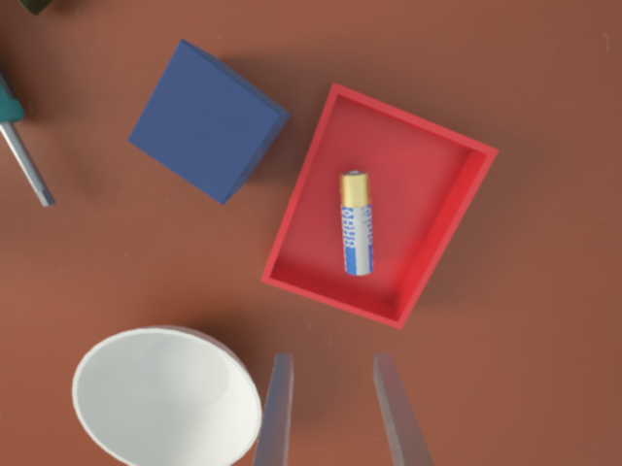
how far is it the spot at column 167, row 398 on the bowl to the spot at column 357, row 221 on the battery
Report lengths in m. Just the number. 0.214
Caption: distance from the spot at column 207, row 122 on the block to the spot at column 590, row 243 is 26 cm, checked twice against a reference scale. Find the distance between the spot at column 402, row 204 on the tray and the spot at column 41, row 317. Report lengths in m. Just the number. 0.286
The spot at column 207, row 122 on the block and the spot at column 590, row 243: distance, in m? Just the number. 0.26
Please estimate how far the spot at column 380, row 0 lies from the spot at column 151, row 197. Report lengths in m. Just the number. 0.187
